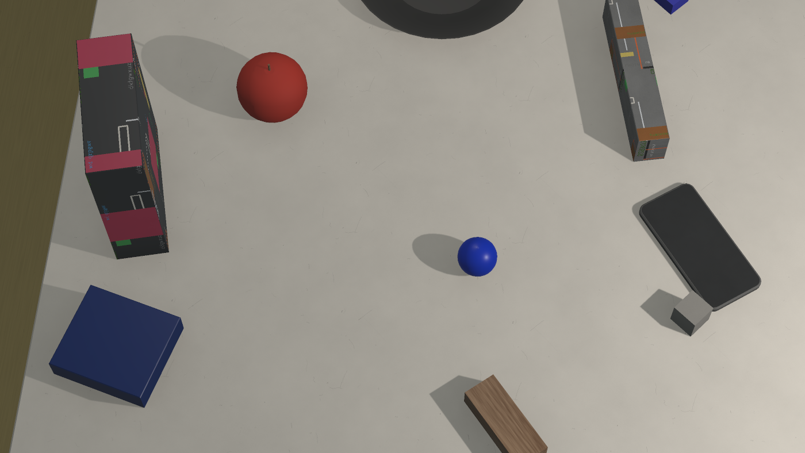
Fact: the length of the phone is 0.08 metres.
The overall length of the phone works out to 0.08 metres.
